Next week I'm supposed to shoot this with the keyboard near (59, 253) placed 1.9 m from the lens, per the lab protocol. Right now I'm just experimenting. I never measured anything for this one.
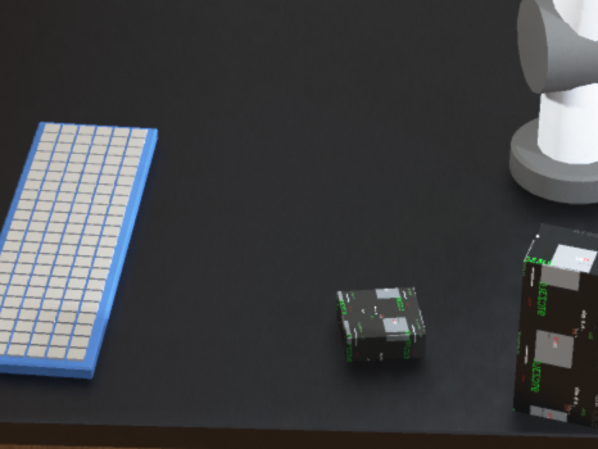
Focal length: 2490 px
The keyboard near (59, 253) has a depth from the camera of 2.49 m.
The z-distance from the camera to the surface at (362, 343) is 2.36 m.
